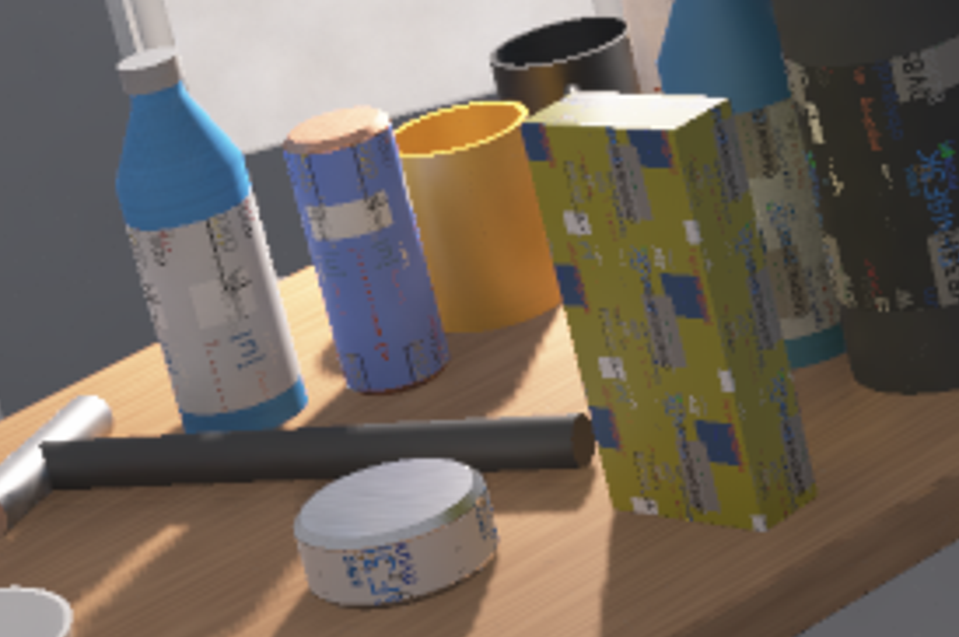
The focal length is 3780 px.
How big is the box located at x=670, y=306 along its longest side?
It's 0.6 feet long.

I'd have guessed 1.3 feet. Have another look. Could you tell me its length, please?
I'd say 0.6 feet.

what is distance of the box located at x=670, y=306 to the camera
It's about 5.1 feet away.

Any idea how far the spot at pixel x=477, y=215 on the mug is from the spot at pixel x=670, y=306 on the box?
Looks like 1 foot.

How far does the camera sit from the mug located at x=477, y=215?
It's 6.1 feet away.

